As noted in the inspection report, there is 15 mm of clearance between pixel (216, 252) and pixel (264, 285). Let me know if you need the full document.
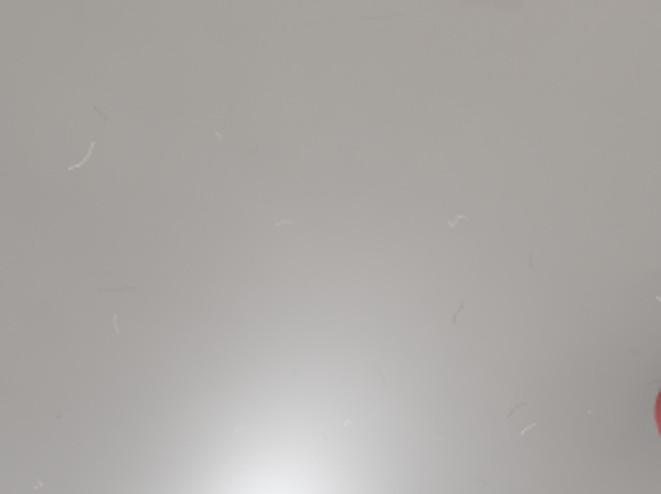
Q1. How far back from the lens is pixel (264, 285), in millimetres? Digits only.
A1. 198

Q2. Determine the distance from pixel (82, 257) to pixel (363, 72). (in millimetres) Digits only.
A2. 91

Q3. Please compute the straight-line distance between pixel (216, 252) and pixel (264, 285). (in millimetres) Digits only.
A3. 15

